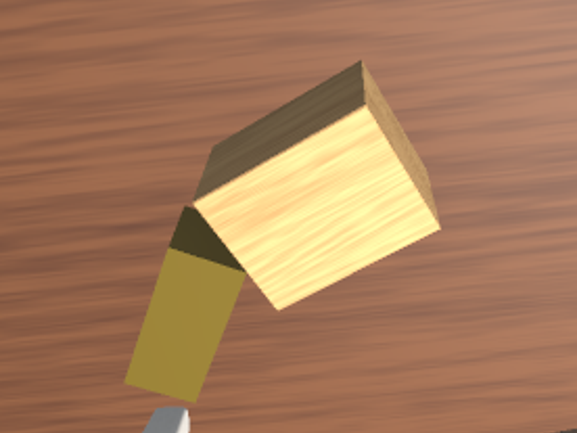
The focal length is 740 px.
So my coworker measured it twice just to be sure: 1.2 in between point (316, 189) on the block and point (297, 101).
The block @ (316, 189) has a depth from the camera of 6.4 in.
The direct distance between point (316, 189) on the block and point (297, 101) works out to 1.2 in.
